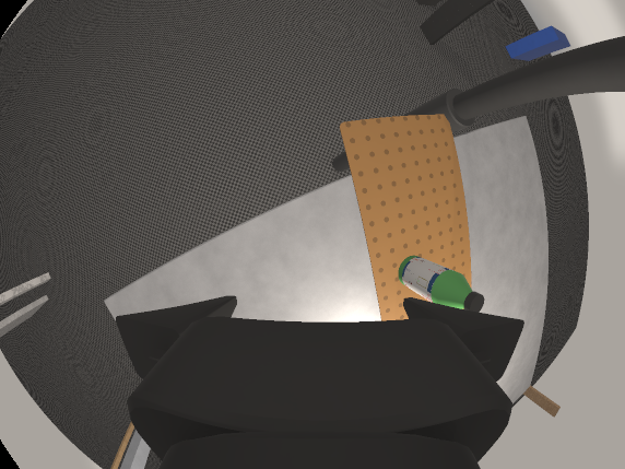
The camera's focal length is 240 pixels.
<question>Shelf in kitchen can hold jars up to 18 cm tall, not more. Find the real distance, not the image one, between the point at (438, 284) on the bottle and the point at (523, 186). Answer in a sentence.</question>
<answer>The distance is about 47.9 cm.</answer>
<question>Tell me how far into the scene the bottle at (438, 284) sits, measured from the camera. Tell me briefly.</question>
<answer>Maybe 30.5 cm.</answer>
